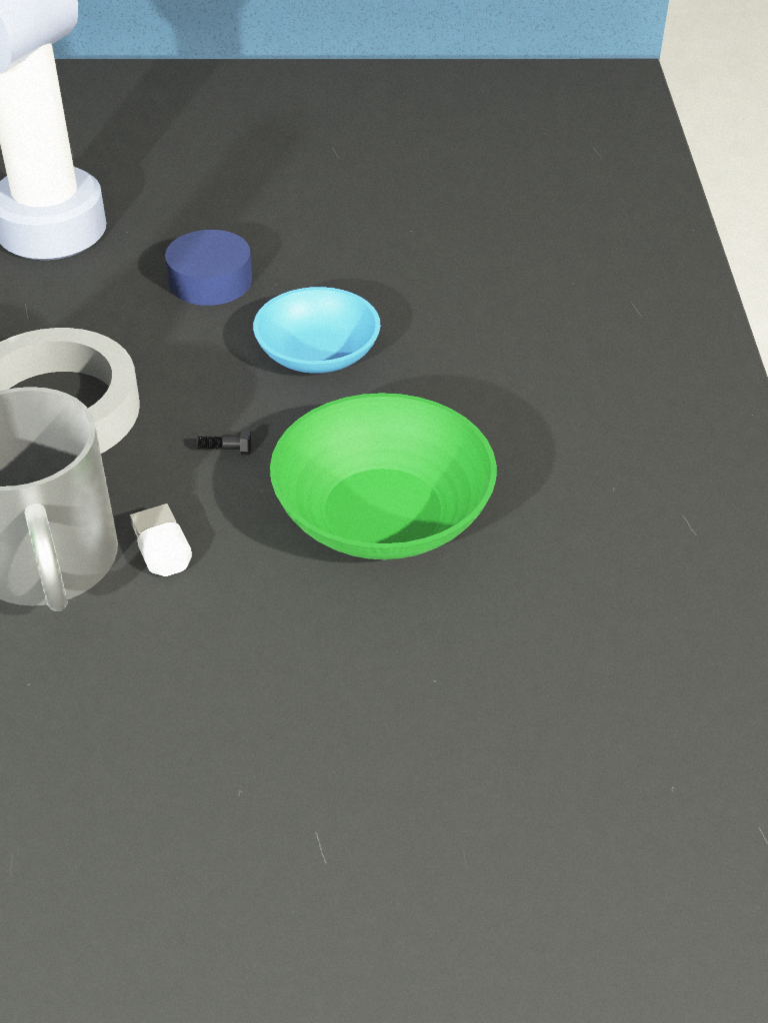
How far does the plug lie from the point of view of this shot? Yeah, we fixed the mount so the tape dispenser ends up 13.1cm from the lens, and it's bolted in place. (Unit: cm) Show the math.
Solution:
Actual size ≈ 2.4 cm
Endpoints: (140, 550), (181, 530)
Apparent size = sqrt((181 - 140)^2 + (550 - 530)^2) = 46 px
Focal length ≈ 1340 px
Depth = focal length * actual size / apparent size = 1340 * 2.4 / 46 = 69.9 cm
